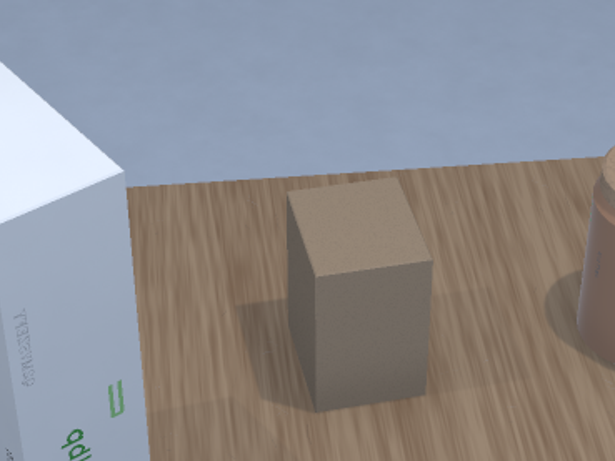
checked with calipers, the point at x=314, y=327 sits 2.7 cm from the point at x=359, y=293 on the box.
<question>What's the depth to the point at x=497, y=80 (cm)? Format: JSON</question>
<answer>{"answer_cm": 217.4}</answer>
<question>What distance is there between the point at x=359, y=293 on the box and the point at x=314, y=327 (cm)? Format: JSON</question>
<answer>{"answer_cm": 2.7}</answer>
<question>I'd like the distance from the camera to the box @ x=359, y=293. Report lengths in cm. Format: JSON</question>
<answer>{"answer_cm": 74.9}</answer>
